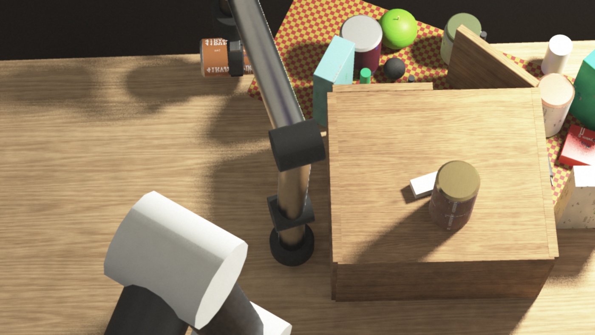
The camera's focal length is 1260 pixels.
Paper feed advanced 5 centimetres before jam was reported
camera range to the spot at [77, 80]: 227 centimetres.
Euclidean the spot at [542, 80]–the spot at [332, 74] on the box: 36 centimetres.
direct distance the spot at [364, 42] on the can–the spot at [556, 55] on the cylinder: 34 centimetres.
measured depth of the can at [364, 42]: 217 centimetres.
